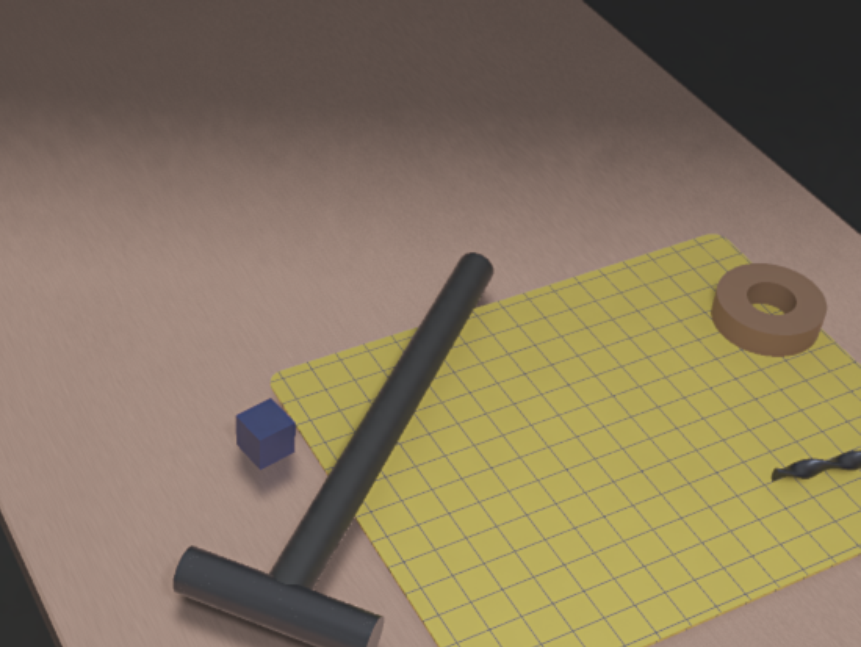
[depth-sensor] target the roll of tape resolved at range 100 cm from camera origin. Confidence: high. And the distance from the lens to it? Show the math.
Depth ≈ 100.0 cm, as given
So the depth is 100.0 cm.
